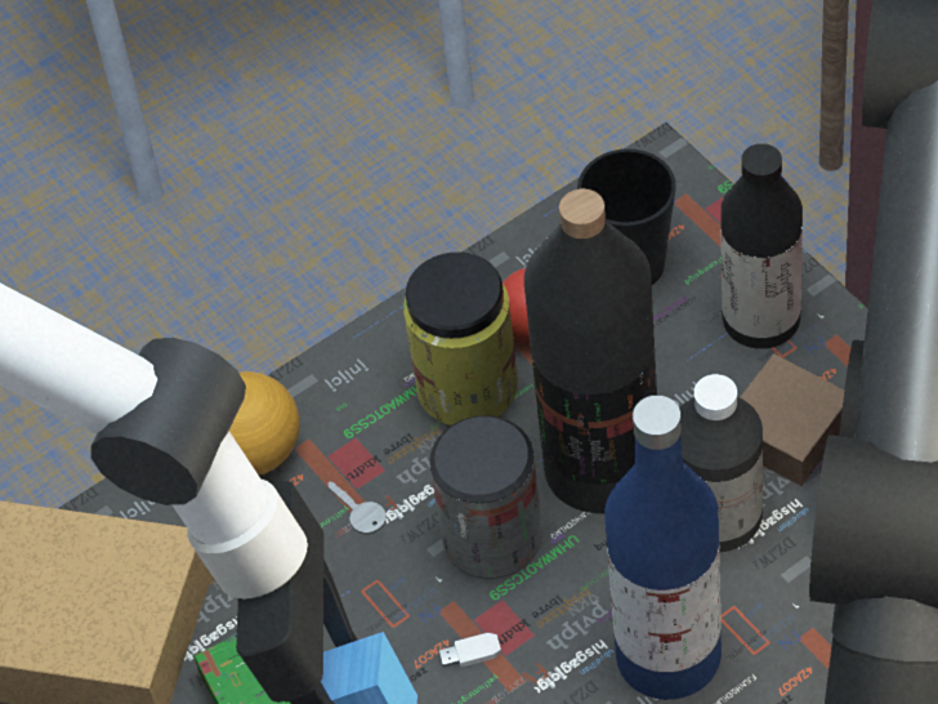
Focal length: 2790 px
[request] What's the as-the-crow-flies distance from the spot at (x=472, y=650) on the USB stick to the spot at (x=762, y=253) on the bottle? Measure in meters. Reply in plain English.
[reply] The distance is about 0.36 metres.
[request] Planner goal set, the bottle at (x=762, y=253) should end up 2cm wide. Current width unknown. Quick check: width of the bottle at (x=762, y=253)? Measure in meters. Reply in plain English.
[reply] Around 0.06 metres, I'd say.
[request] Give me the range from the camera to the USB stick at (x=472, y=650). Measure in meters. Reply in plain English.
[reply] Depth: 2 metres.
